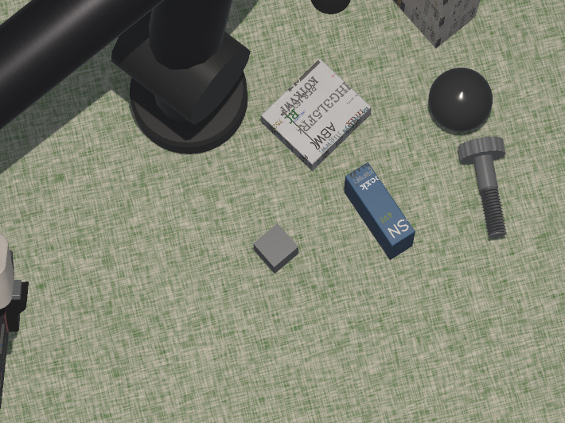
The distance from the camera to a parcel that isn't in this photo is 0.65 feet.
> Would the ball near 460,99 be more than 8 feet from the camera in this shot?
No.
